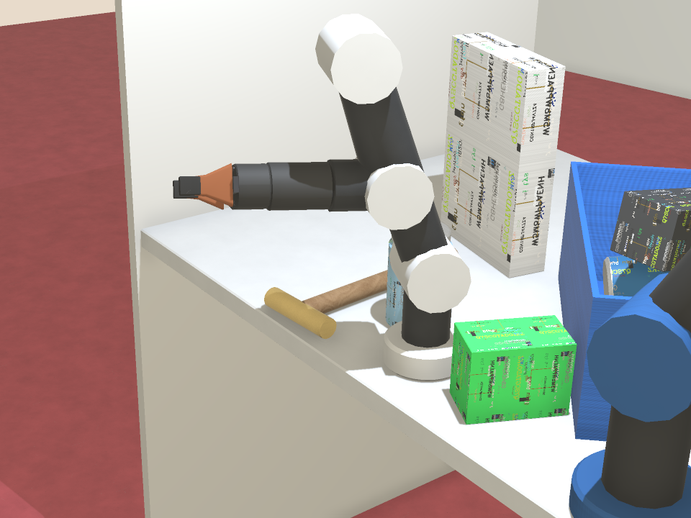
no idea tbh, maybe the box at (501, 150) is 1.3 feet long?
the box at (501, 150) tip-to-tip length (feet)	1
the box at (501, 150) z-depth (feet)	5.2
